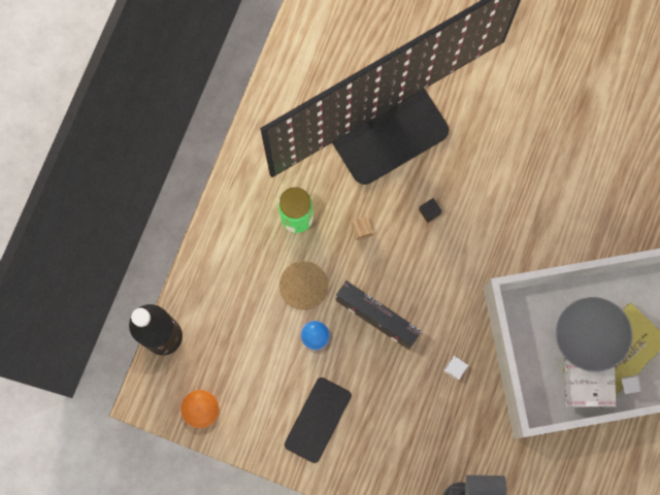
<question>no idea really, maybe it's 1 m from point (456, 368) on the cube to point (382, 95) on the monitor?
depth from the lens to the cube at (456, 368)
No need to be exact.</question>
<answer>approx. 2.4 m</answer>
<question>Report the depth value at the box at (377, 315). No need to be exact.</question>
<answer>approx. 2.4 m</answer>
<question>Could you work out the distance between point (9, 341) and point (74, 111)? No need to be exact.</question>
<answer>approx. 0.5 m</answer>
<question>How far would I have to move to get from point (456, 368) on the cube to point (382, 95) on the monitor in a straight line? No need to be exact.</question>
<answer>approx. 0.5 m</answer>
